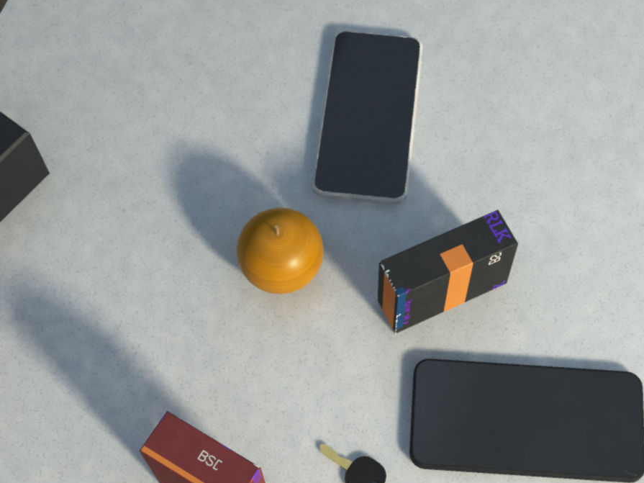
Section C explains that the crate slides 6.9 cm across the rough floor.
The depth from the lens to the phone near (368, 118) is 87.5 cm.
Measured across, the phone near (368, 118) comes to 6.9 cm.
